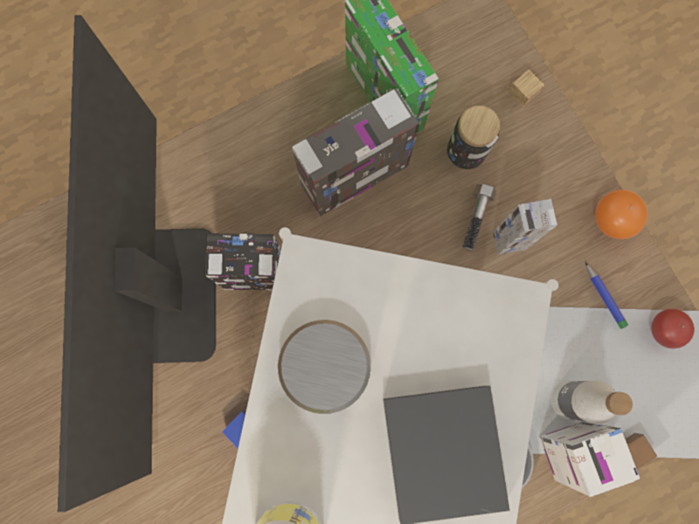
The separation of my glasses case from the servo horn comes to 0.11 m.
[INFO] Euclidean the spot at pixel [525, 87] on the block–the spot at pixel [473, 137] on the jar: 0.185 m
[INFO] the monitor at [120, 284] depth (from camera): 0.944 m
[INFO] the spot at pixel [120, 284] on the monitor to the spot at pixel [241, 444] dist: 0.345 m
